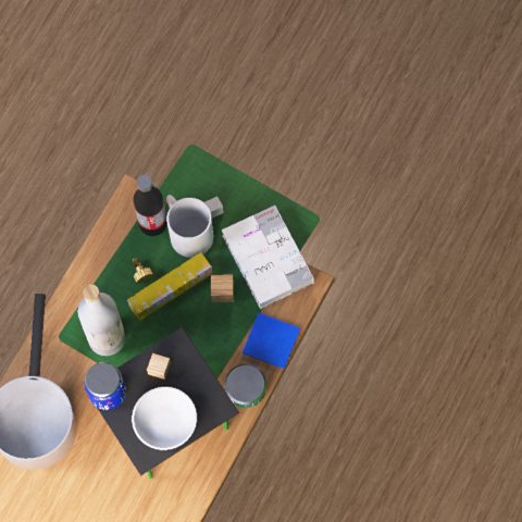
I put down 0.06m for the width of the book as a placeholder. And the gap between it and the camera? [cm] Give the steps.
Actual size ≈ 12.7 cm
Edges: (240, 270), (294, 242)
Size in pixels = √((294 − 240)² + (270 − 242)²) = 61 px
Focal length ≈ 1730 px
Depth = focal length × actual size ÷ size in pixels = 1730 × 12.7 ÷ 61 = 360.2 cm
